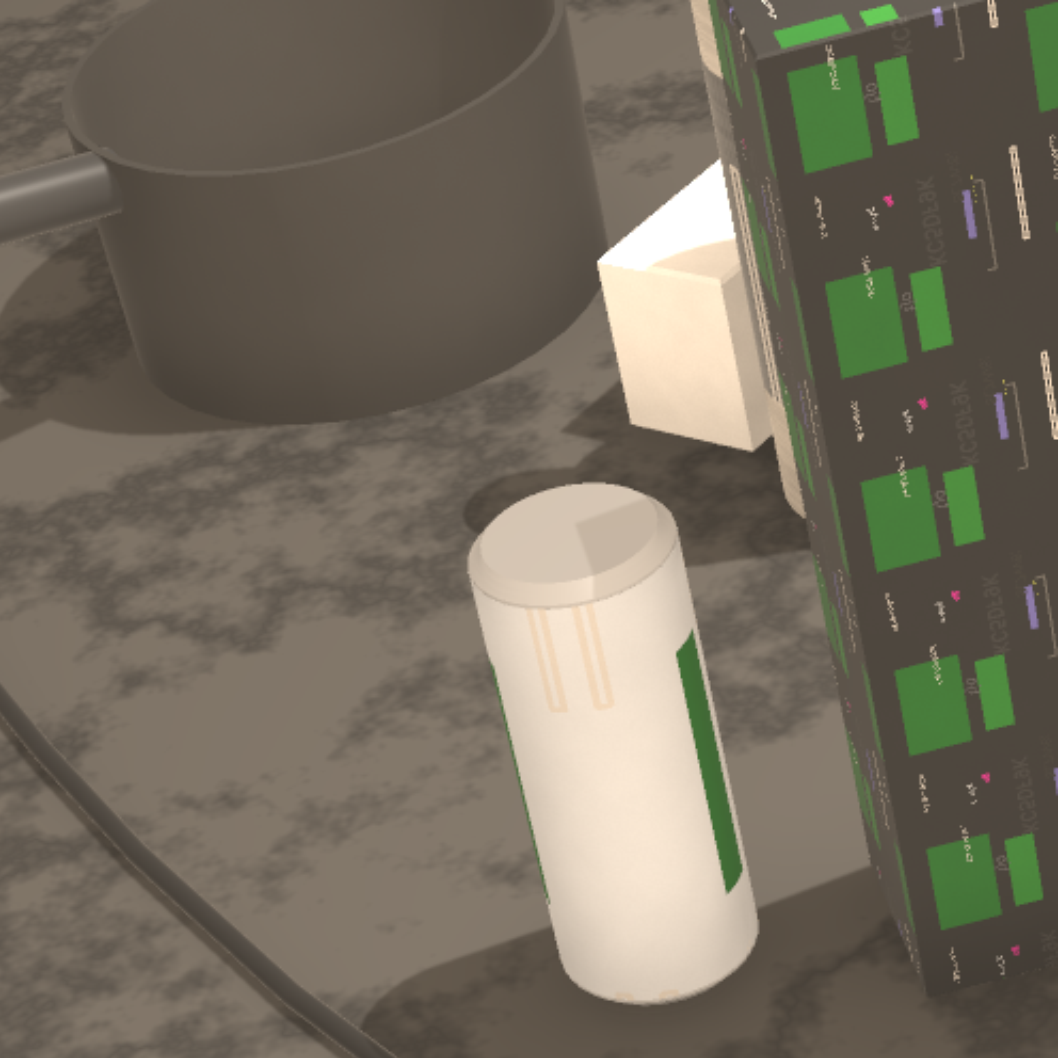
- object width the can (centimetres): 5.2
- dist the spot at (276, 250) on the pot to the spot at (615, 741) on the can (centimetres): 35
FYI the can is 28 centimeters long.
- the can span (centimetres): 28
